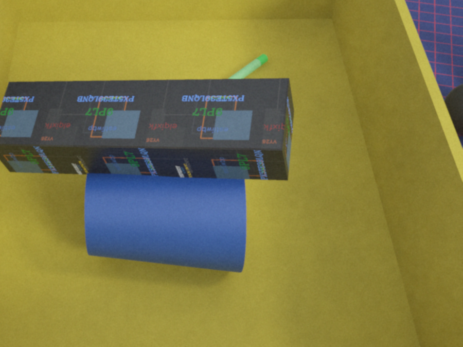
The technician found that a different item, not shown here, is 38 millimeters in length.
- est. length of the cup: 97 millimeters
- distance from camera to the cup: 429 millimeters
